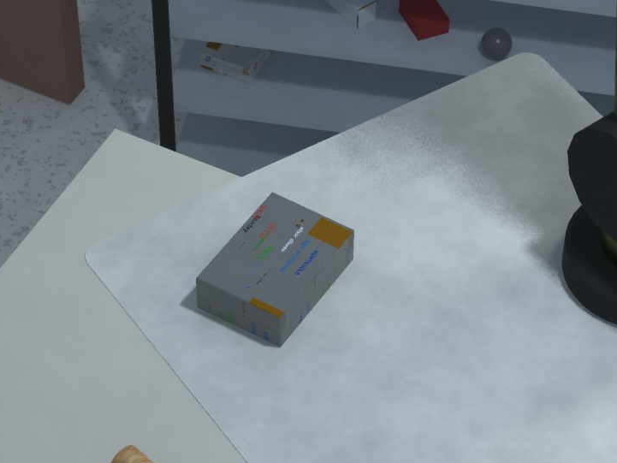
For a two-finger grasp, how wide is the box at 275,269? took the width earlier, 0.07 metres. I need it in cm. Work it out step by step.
Actual span = 7.0 cm (as stated)
So the width is 7.0 cm.
